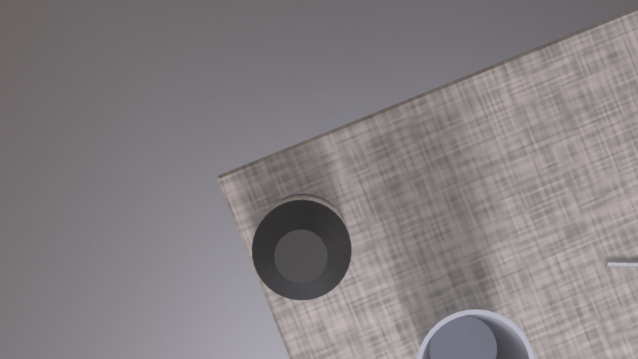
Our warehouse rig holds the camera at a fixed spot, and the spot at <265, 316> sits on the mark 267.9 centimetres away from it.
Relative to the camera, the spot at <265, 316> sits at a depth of 267.9 centimetres.
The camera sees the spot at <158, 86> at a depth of 267.1 centimetres.
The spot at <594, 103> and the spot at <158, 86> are 101 centimetres apart.
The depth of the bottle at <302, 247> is 153.8 centimetres.
